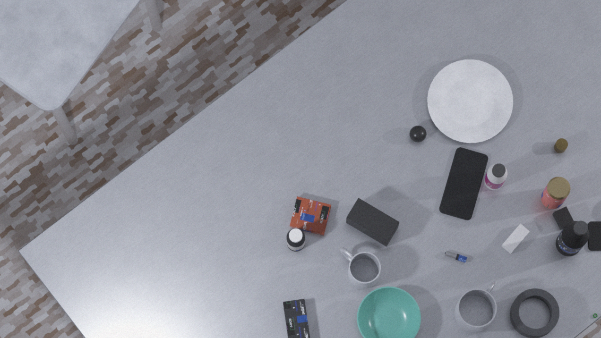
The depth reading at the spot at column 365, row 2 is 5.07 meters.
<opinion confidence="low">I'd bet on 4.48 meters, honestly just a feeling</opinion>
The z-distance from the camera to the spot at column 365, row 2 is 5.07 meters.
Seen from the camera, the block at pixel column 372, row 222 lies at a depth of 4.88 meters.
